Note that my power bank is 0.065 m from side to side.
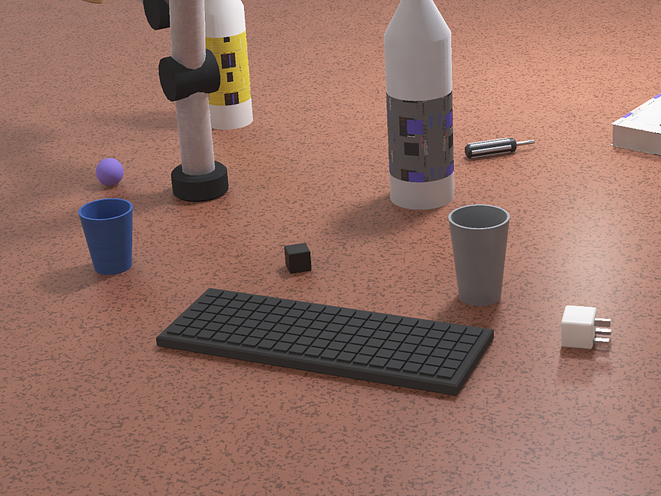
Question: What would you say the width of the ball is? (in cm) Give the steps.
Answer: Distance from the camera ≈ 207.5 cm
Opposite edges: (97, 166), (121, 177)
Apparent span = √((121 − 97)² + (177 − 166)²) = 26 px
Focal length ≈ 1450 px
Physical span = distance from the camera × apparent span / focal length = 207.5 × 26 / 1450 = 3.7 cm
